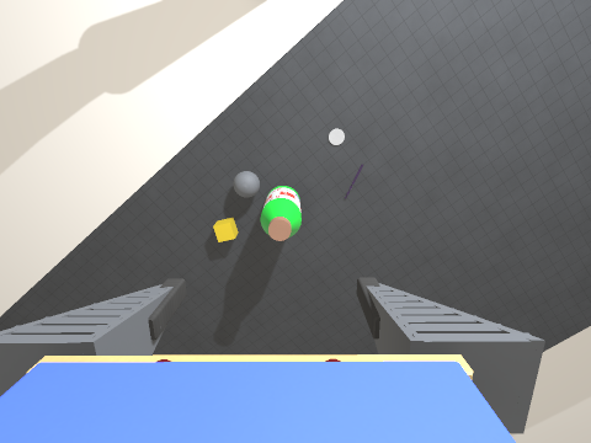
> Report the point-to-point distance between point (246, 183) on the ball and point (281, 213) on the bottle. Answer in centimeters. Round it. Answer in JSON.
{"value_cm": 10}
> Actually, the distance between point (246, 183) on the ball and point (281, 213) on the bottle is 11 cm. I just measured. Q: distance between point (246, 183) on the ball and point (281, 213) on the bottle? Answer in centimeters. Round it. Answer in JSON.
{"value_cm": 11}
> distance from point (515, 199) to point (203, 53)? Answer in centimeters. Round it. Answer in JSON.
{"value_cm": 111}
